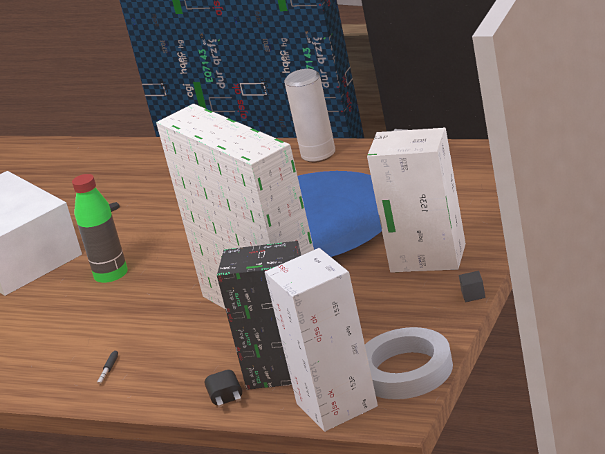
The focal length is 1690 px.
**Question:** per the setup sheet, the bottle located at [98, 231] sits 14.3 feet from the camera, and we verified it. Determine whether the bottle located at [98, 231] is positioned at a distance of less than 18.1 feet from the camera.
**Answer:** yes

